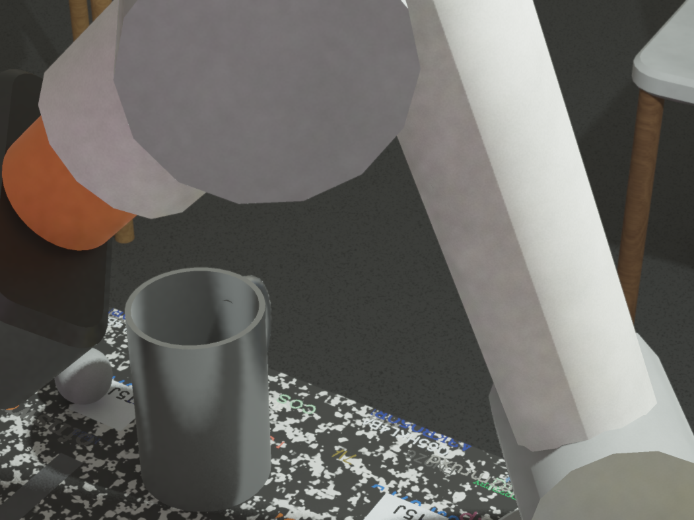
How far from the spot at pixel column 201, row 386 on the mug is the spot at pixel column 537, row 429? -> around 18.9 cm
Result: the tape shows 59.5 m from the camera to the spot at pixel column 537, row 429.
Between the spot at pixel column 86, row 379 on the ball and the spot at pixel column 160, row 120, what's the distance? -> around 44.4 cm
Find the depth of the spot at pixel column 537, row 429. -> I think there's been a mix-up: it looks like 59.5 cm, not 59.5 m.
